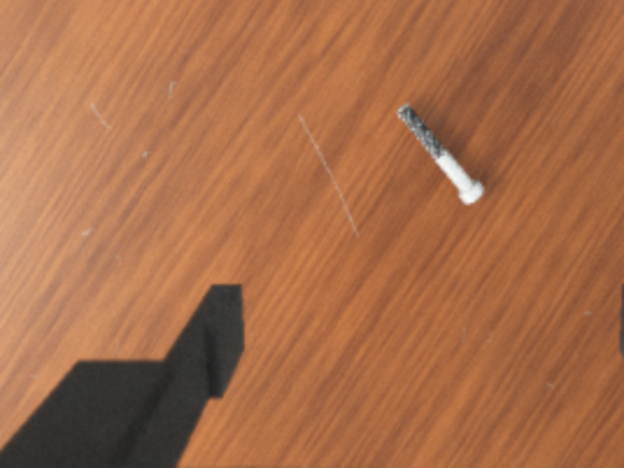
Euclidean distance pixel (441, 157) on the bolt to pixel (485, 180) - 2.2 cm
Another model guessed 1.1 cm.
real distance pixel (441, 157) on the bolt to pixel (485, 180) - 2.2 cm
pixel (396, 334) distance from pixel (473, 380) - 3.6 cm
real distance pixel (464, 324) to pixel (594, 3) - 13.2 cm
